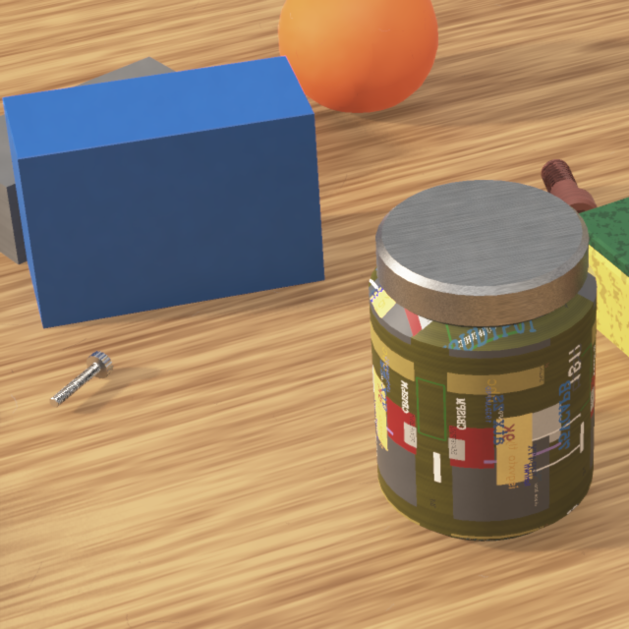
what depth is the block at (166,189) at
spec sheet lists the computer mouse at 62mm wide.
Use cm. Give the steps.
Real size ~ 10.9 cm
Edges: (19, 213), (317, 167)
Apparent size = sqrt((317 - 19)**2 + (213 - 167)**2) = 302 px
Focal length ~ 2190 px
Depth = focal length * real size / apparent size = 2190 * 10.9 / 302 = 79.0 cm
